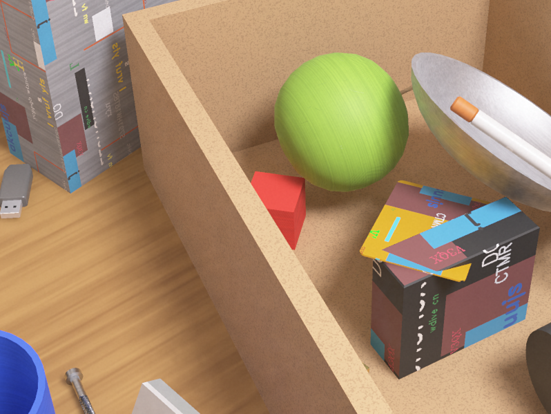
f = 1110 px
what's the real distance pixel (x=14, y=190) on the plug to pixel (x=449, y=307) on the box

about 11.5 inches

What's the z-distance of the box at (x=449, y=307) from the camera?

about 22.4 inches

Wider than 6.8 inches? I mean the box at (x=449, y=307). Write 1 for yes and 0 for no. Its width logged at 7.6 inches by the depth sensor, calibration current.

1

